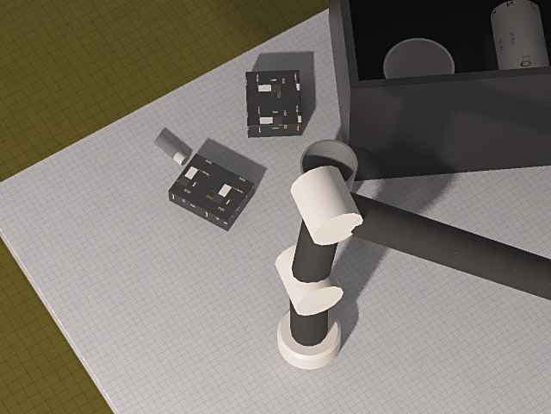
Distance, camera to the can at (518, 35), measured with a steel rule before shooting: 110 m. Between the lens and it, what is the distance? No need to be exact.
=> About 2.6 m, going by the photo. Is 110 m a typo?
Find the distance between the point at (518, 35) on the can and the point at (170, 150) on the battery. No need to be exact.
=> 0.5 m
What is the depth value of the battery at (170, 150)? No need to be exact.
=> 2.6 m
